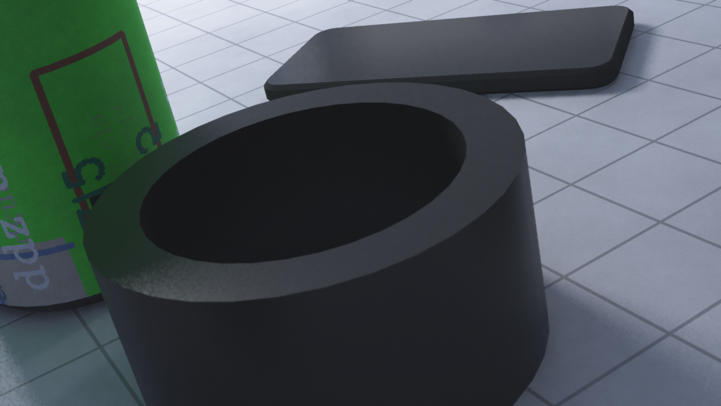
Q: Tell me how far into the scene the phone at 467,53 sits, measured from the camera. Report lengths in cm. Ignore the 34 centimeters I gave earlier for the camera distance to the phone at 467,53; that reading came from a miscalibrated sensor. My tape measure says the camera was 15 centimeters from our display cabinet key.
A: 37.8
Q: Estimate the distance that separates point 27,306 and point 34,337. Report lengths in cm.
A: 1.1
